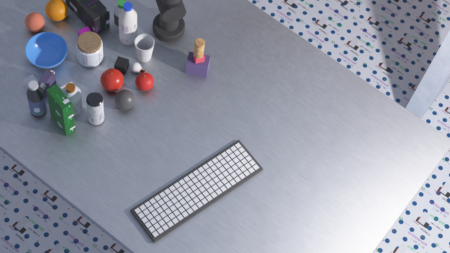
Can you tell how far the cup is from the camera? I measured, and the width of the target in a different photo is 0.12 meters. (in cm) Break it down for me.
Physical size ≈ 6.0 cm
Edges: (135, 47), (153, 47)
Size in pixels = 153 − 135 = 18 px
Focal length ≈ 880 px
Distance = focal length × physical size ÷ size in pixels = 880 × 6.0 ÷ 18 = 293.3 cm
